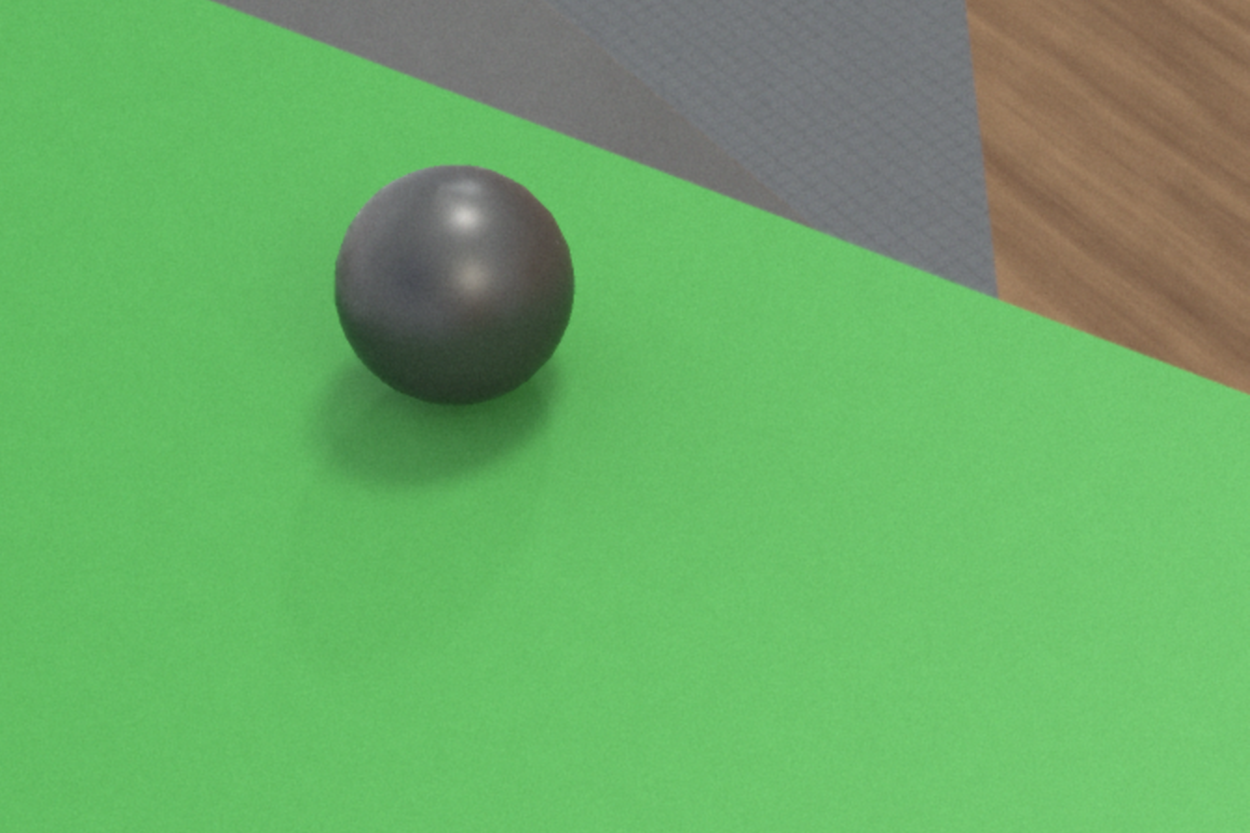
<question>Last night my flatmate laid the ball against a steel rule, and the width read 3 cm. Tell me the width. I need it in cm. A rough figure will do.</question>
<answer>3</answer>
